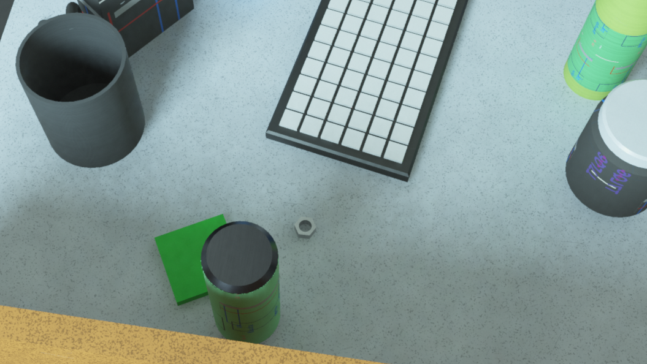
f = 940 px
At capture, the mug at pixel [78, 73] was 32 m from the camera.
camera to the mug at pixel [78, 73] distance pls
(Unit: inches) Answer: That 32 m doesn't fit this picture. I'd estimate 32.2 inches.
